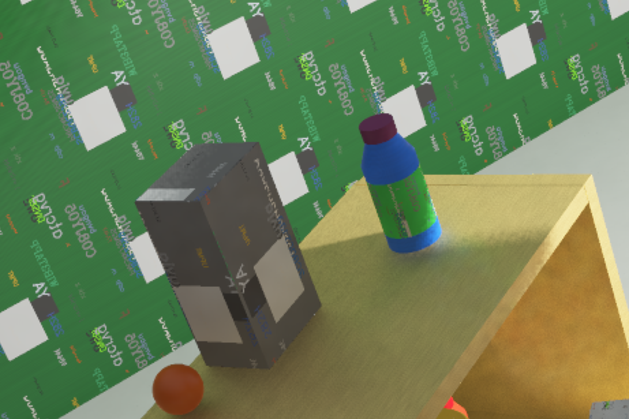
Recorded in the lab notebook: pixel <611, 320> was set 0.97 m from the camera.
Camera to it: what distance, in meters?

0.97

